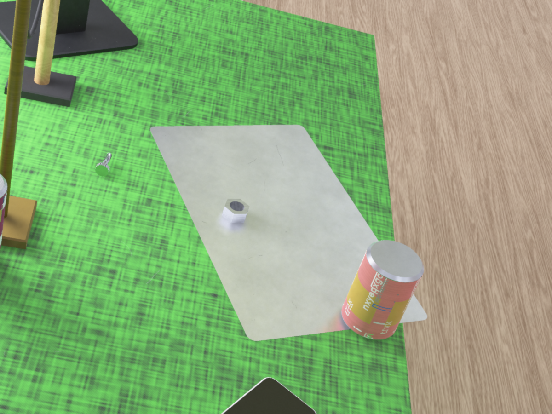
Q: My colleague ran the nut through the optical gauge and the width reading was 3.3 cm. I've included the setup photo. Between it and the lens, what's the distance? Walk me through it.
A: True size ~ 3.3 cm (as stated)
Edge pixels: (224, 207), (246, 214)
Apparent size = sqrt((246 - 224)**2 + (214 - 207)**2) = 23 px
Focal length ~ 940 px
Distance from the camera = focal length * true size / apparent size = 940 * 3.3 / 23 = 134.9 cm
